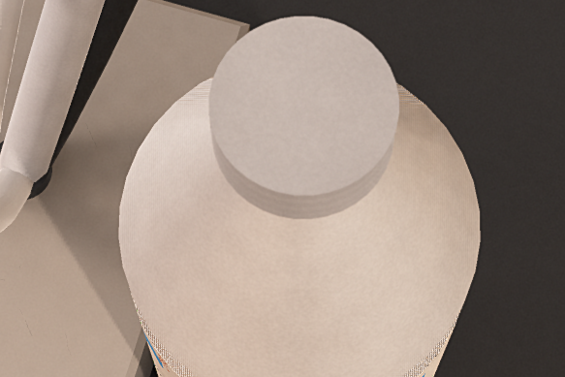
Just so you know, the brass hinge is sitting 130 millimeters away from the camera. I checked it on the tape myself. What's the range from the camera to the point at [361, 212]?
Roughly 299 millimeters from the viewpoint.

